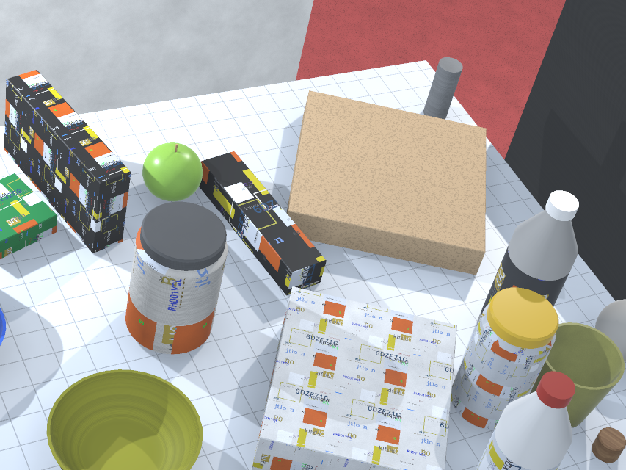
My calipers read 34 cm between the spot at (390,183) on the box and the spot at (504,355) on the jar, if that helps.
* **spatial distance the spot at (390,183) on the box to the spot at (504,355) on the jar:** 34 cm.
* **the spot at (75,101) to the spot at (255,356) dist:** 79 cm.
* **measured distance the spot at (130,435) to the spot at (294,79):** 105 cm.
